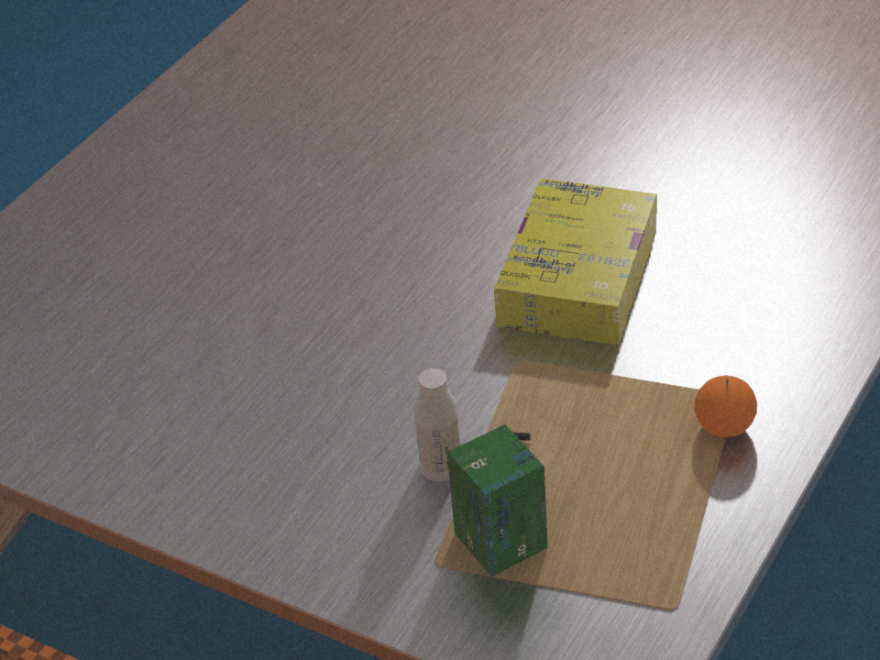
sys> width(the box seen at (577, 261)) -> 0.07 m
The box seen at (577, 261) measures 0.07 m across.
